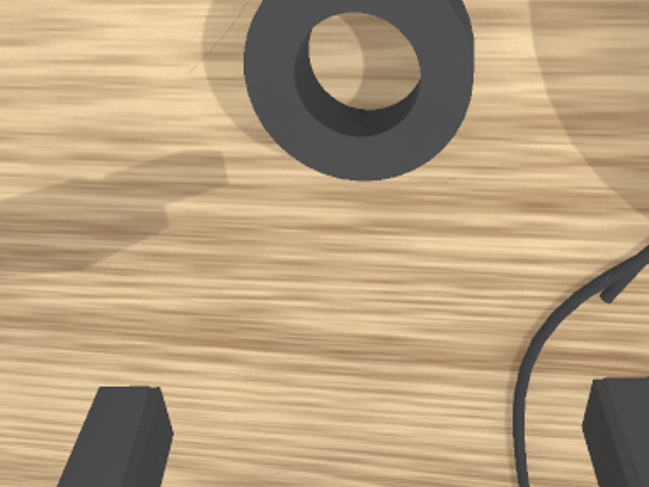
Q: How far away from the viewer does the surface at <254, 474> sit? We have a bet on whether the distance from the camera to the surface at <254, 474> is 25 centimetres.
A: 30.1 centimetres
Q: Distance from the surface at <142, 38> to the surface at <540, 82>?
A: 11.1 centimetres
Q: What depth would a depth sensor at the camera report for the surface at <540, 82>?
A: 19.6 centimetres
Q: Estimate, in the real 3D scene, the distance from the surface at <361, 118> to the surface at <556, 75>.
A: 5.3 centimetres
